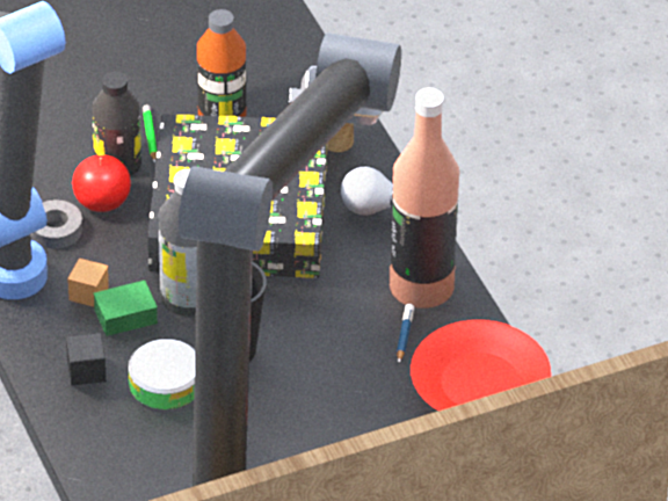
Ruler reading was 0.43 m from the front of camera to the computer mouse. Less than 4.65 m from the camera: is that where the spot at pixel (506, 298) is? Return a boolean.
false
